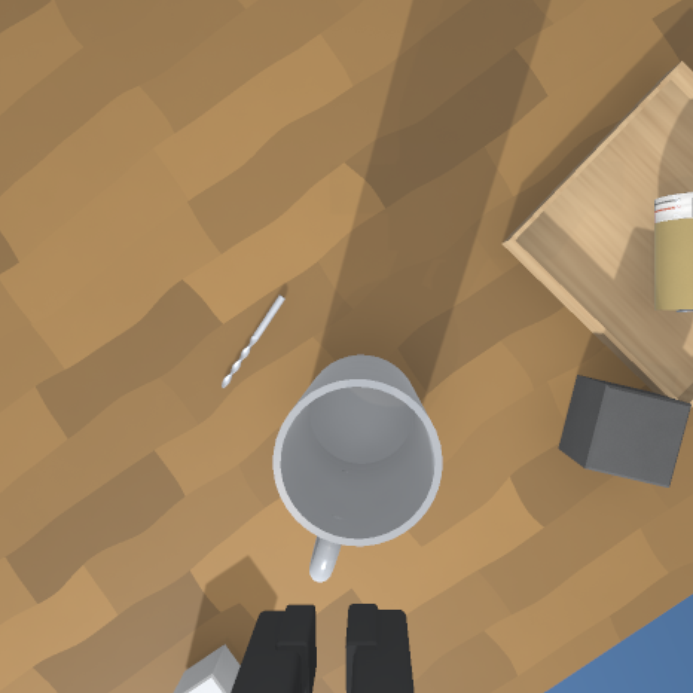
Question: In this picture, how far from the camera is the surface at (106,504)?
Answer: around 35 centimetres

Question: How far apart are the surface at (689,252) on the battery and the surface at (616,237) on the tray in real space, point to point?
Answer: around 4 centimetres

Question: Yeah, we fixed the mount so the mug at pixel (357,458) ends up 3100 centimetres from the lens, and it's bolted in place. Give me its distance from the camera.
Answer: I think there's been a mix-up: it looks like 34 centimetres, not 3100 centimetres.

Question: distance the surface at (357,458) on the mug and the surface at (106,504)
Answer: around 15 centimetres

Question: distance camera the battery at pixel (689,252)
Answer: around 30 centimetres

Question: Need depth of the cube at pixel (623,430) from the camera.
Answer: around 29 centimetres

